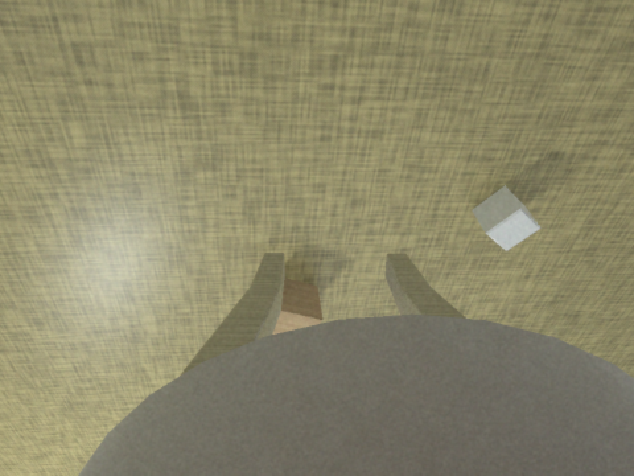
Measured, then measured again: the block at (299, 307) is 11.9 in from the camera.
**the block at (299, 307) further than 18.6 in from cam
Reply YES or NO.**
NO

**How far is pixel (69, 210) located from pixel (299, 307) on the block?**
around 6 in

